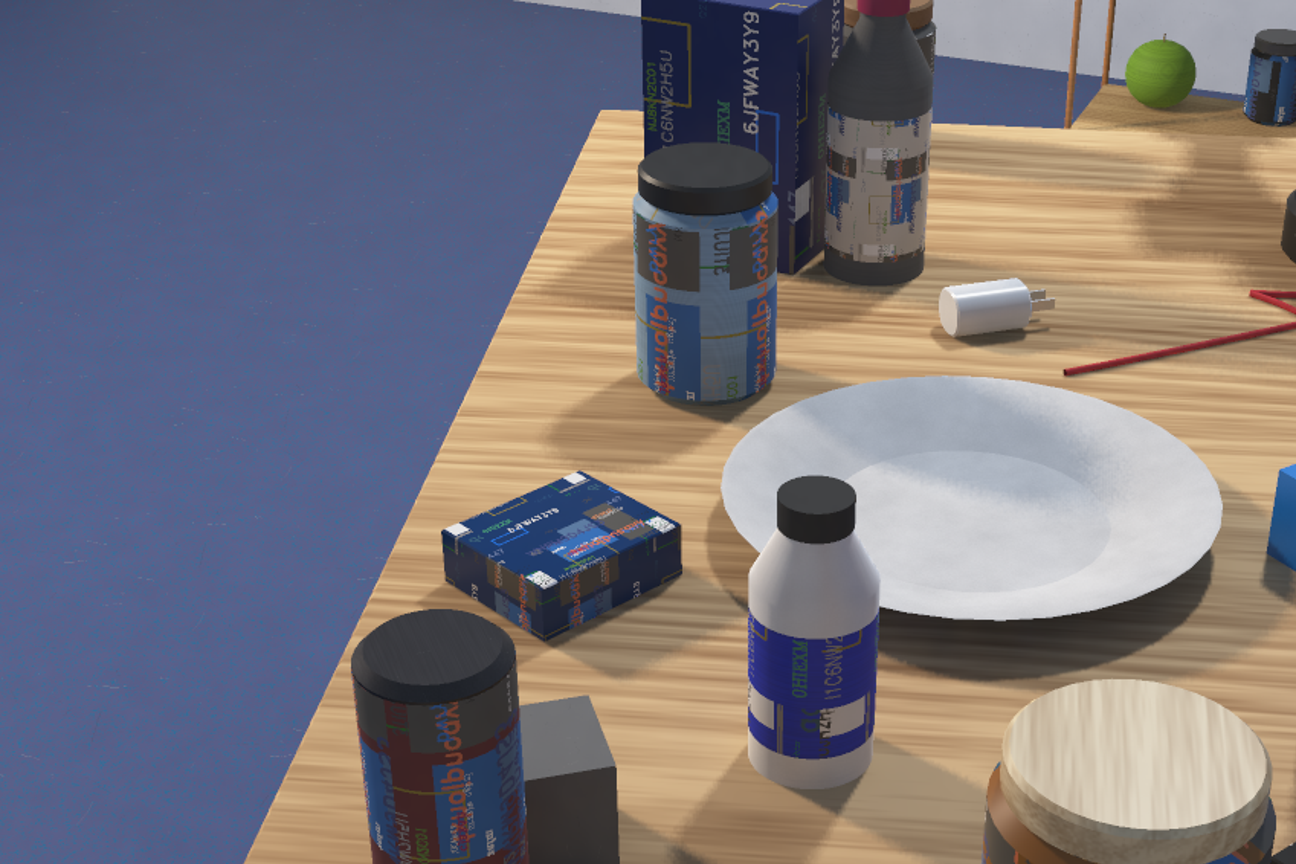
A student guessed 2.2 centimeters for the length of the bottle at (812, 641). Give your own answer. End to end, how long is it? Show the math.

Distance ~ 83.0 cm
Endpoints: (807, 788), (818, 477)
Apparent size = sqrt((818 - 807)**2 + (788 - 477)**2) = 311 px
Focal length ~ 2140 px
Physical size = distance * apparent size / focal length = 83.0 * 311 / 2140 = 12.1 cm
